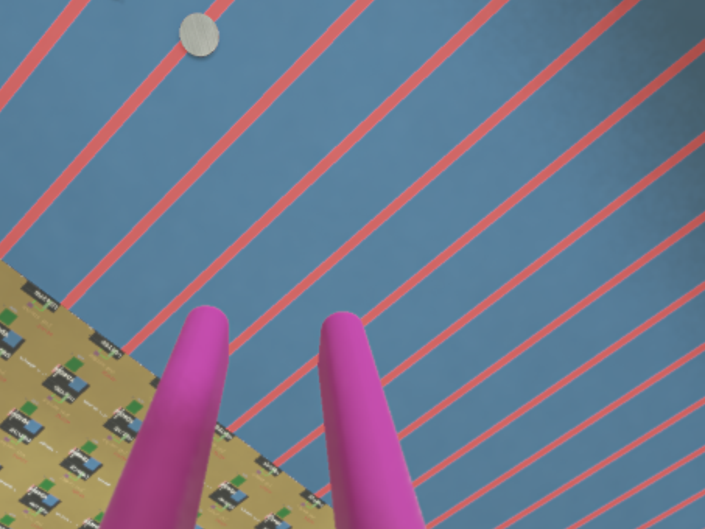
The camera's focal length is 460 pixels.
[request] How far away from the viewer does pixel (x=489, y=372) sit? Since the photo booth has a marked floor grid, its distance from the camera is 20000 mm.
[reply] 20000 mm can't be right. It looks like about 399 mm.
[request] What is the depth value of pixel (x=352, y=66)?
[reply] 289 mm.
